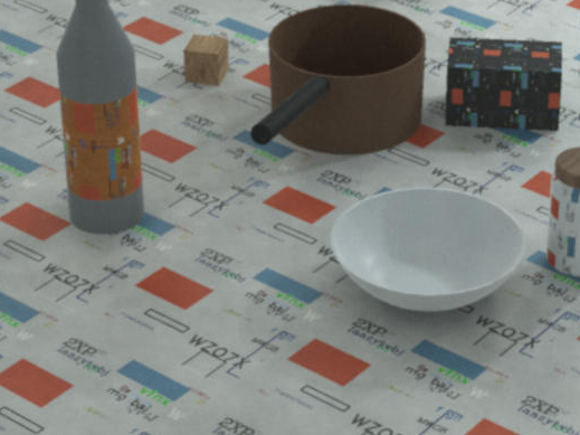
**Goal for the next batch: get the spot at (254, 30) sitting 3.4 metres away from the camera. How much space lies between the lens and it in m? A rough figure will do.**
2.4

